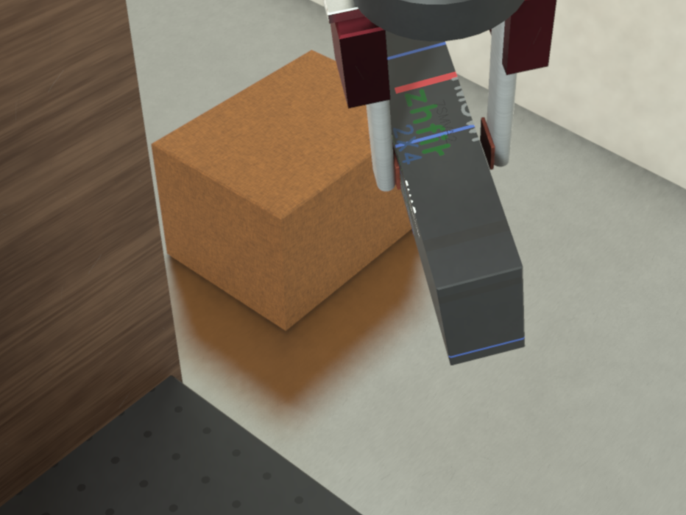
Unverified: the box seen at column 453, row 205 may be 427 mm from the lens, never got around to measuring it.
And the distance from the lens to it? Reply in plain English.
The z-distance from the camera to the box seen at column 453, row 205 is 475 mm.
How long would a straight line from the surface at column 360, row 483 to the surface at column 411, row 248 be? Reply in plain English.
Taking depth into account, the surface at column 360, row 483 and the surface at column 411, row 248 are 692 mm apart.
